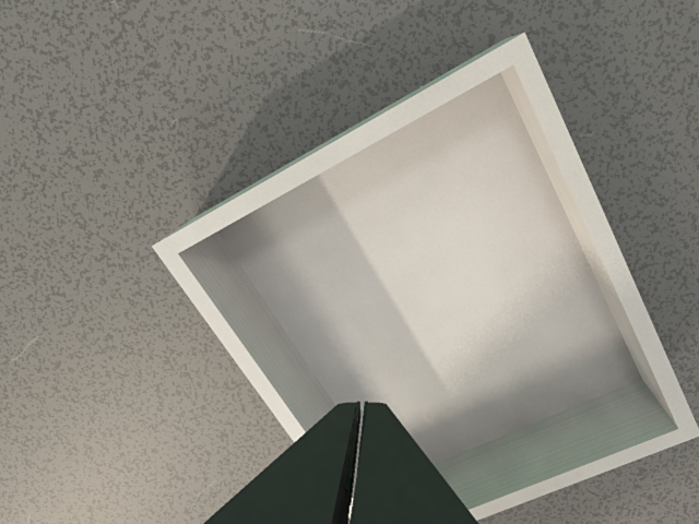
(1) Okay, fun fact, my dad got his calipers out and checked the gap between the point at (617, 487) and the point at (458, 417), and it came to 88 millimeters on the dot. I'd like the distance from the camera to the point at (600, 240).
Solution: approximately 171 millimeters
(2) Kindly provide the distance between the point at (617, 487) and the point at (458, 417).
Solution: 88 millimeters
